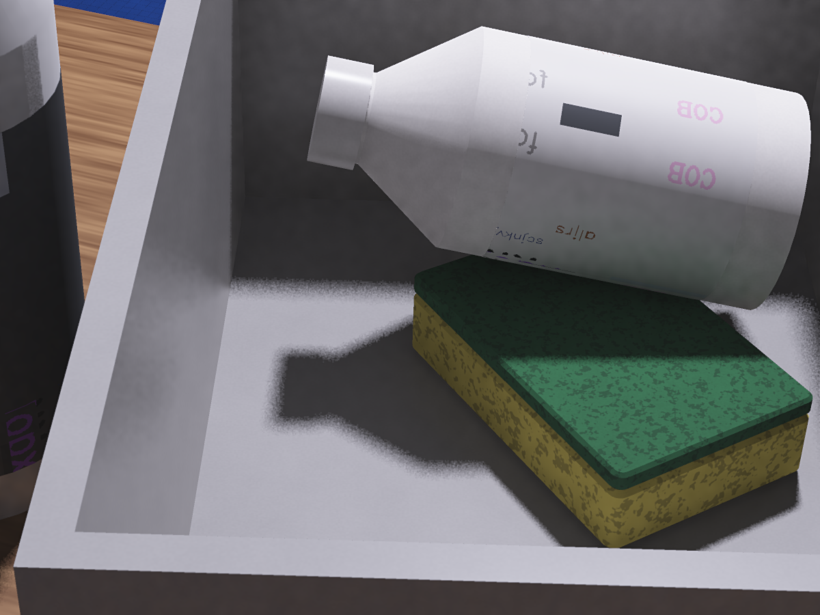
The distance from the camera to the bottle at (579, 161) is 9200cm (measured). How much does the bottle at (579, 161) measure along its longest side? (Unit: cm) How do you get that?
9200cm can't be right, so I'll go by the picture.
Depth ≈ 49.8 cm
Edges: (316, 107), (801, 207)
Apparent size = sqrt((801 - 316)^2 + (207 - 107)^2) = 495 px
Focal length ≈ 1840 px
True size = depth * apparent size / focal length = 49.8 * 495 / 1840 = 13.4 cm
